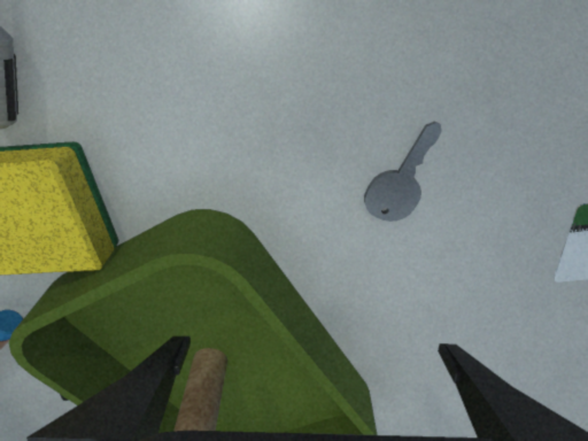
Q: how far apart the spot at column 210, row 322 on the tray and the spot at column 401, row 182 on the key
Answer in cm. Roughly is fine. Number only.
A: 15
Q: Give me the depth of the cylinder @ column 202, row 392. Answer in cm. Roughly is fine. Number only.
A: 23
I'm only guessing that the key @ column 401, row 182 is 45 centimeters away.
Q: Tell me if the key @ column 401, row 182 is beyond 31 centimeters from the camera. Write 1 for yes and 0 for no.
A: 0
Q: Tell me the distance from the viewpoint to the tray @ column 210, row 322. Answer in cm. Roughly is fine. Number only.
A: 24
